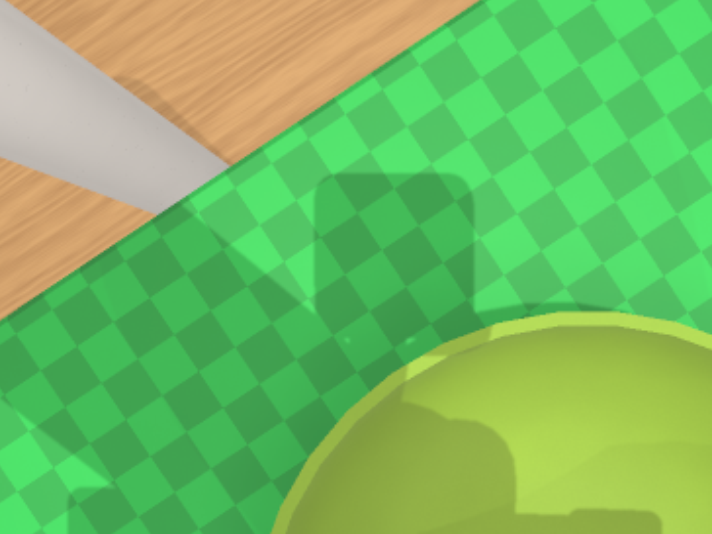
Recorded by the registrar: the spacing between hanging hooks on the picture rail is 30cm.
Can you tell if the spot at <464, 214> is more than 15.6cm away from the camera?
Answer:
Yep
